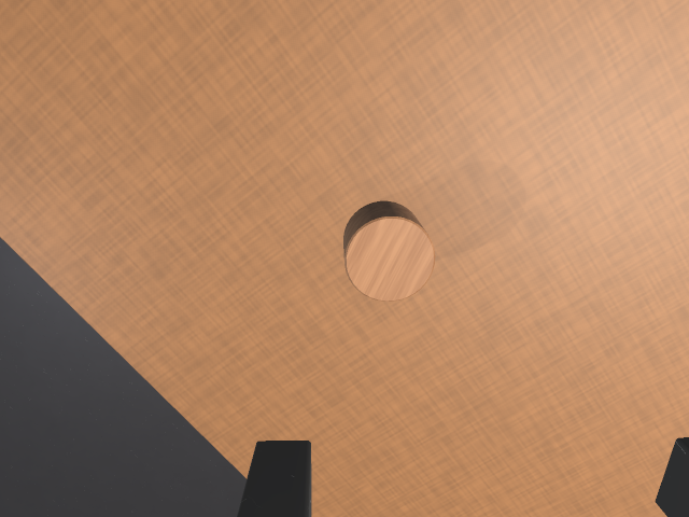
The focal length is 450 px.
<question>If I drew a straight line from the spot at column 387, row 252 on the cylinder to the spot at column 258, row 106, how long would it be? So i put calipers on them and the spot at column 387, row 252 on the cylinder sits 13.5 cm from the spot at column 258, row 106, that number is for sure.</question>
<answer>13.5 cm</answer>
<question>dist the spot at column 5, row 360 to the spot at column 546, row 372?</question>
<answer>152.7 cm</answer>
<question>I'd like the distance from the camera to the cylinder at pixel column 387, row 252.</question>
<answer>29.7 cm</answer>
